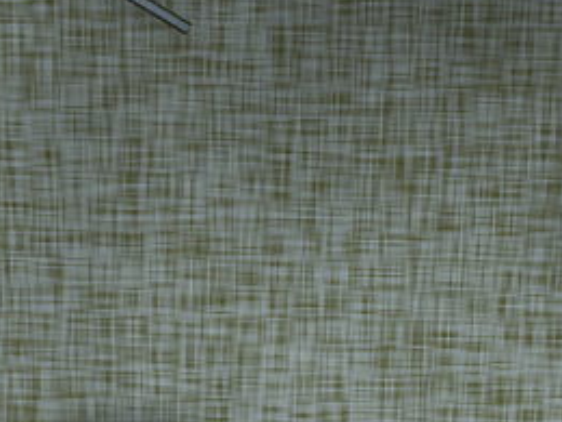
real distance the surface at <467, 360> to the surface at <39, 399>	11 centimeters
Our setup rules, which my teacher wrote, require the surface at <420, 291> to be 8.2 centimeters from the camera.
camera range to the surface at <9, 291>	24.5 centimeters
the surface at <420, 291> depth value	24.8 centimeters
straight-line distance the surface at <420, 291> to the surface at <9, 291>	10.4 centimeters
